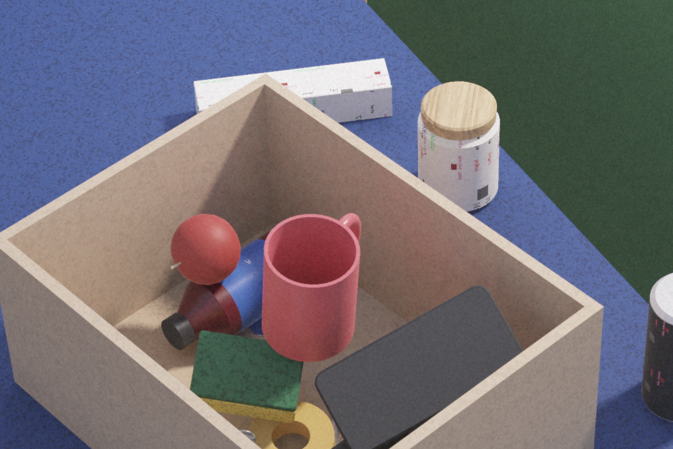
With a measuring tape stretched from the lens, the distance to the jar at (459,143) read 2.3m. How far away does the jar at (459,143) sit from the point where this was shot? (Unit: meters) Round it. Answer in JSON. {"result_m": 2.3}
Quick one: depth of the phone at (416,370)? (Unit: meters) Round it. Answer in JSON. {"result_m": 2}
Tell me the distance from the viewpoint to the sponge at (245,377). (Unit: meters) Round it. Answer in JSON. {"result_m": 2.1}
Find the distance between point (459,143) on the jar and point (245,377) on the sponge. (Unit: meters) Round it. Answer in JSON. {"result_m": 0.4}
